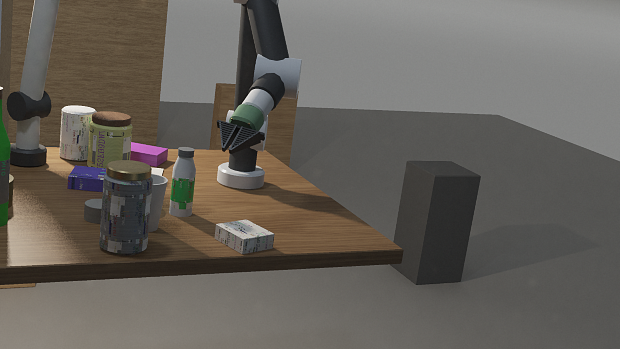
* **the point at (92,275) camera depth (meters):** 1.33
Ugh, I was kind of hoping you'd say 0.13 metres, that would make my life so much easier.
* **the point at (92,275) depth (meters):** 1.33
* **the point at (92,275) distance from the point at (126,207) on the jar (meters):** 0.12
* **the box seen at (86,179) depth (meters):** 1.66
